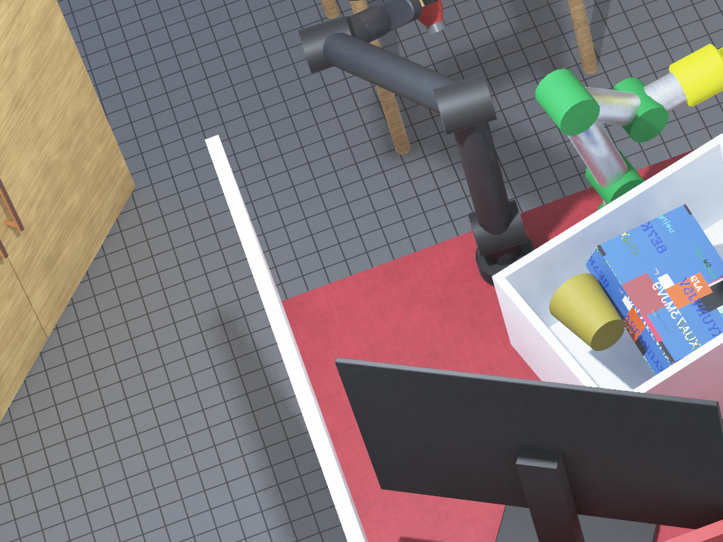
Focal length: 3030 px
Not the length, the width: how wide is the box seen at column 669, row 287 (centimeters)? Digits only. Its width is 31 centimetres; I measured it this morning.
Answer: 31
